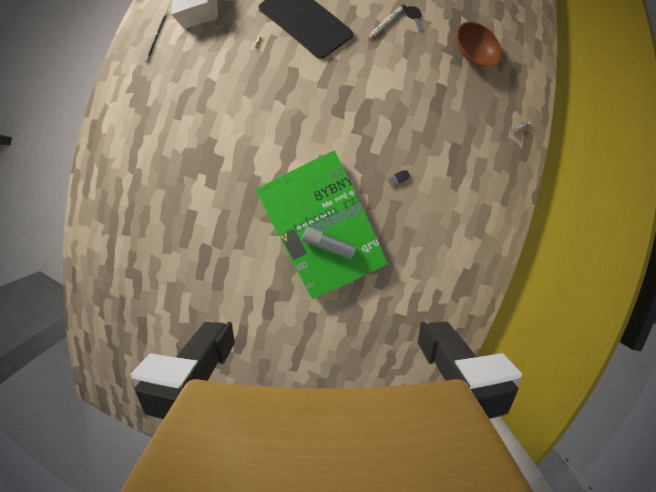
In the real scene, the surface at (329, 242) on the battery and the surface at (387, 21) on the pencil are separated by 36 cm, point to point.
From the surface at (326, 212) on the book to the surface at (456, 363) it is 30.5 cm.
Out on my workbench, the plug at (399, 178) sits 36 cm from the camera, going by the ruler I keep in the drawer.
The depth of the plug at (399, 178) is 36 cm.
